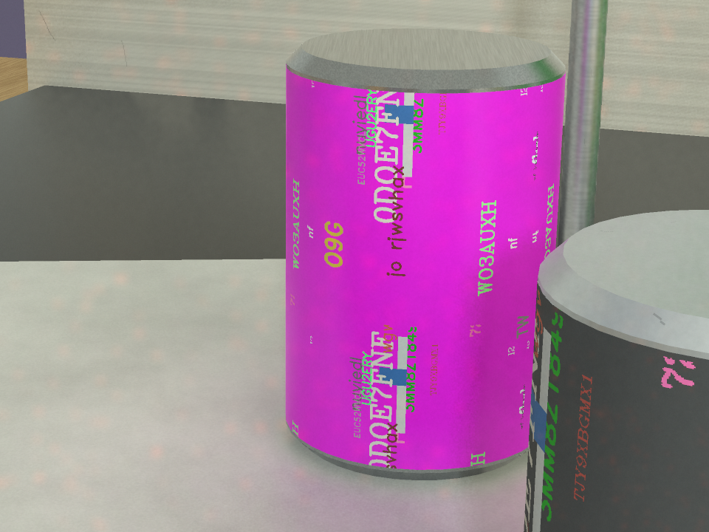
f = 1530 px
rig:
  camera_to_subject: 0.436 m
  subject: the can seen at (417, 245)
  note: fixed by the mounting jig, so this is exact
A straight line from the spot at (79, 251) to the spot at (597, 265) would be 0.463 m long.
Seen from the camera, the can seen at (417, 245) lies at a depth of 0.436 m.
